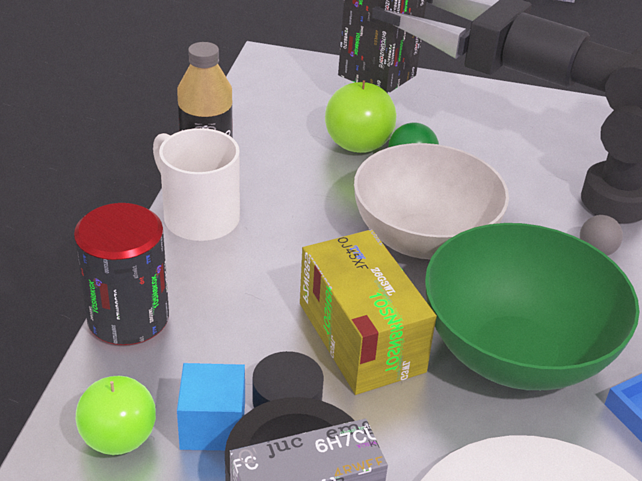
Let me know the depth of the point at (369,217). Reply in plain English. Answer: Estimated at 0.955 m.
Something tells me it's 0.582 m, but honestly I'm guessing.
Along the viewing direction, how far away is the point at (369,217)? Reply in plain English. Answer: 0.955 m.
